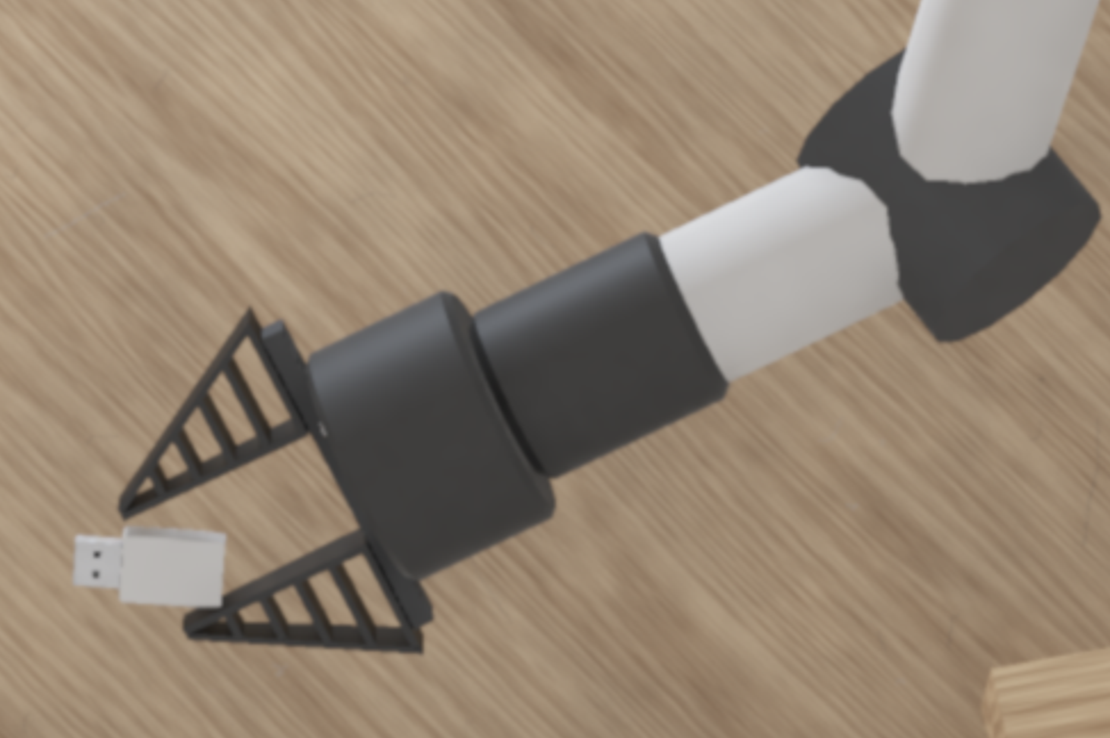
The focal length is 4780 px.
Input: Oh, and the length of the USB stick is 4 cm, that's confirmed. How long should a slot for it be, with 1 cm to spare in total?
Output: That would be 5 cm.
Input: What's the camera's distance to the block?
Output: 140 cm.
